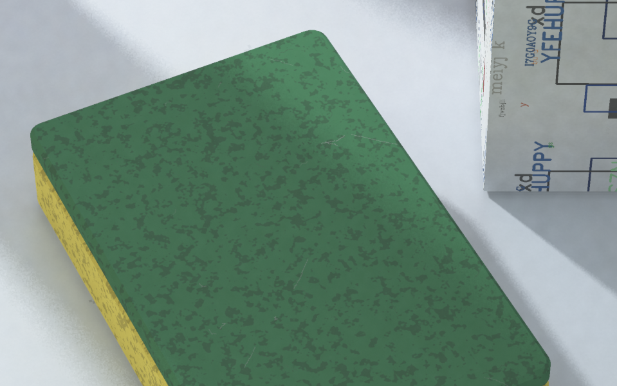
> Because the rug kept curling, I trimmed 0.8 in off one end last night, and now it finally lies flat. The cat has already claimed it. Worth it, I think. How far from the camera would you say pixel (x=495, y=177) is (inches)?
Roughly 26.3 in
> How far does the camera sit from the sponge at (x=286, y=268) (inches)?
Roughly 24.6 in
